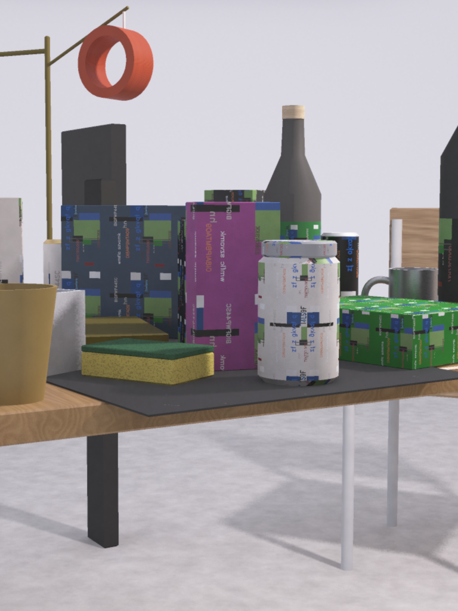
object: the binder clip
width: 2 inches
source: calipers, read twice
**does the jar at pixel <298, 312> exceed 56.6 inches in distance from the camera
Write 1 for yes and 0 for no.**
0

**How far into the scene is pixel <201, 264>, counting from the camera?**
about 41.4 inches

